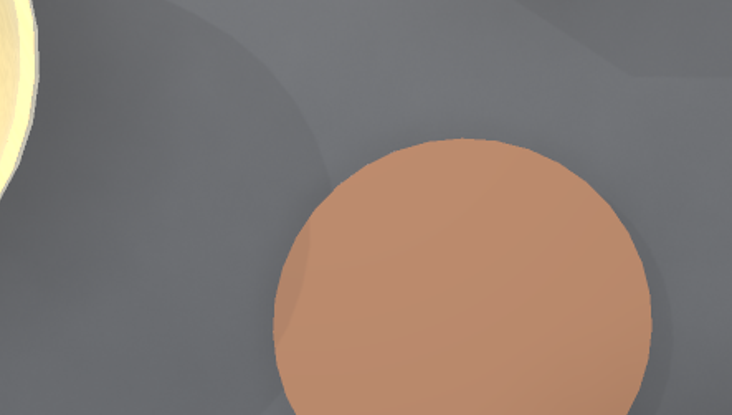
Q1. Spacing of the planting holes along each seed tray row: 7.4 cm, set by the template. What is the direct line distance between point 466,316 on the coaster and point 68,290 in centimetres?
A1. 10.6 cm

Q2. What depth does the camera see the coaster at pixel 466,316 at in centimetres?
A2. 20.4 cm

